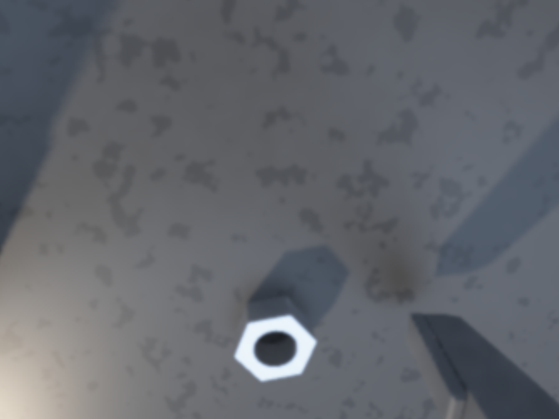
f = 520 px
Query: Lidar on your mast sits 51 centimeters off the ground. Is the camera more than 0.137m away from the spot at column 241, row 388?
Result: nope
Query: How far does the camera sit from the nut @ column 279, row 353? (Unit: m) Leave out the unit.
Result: 0.099
